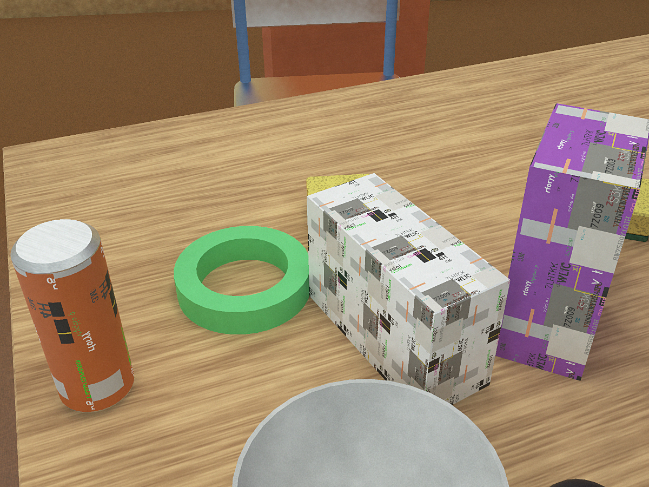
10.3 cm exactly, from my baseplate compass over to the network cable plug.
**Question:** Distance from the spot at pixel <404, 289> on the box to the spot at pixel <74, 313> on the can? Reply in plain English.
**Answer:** Roughly 20.6 cm in a straight line.

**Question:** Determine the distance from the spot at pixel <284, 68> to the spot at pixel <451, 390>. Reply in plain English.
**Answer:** Estimated: 177 cm.

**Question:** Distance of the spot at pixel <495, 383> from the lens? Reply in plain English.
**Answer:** Roughly 51.8 cm from the viewpoint.

